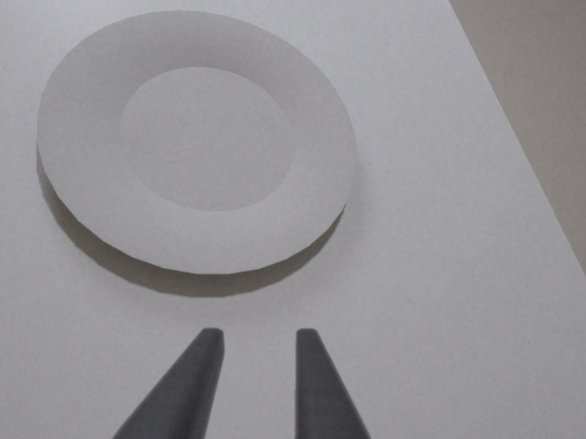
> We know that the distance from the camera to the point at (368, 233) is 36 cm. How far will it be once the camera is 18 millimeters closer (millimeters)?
342 millimeters
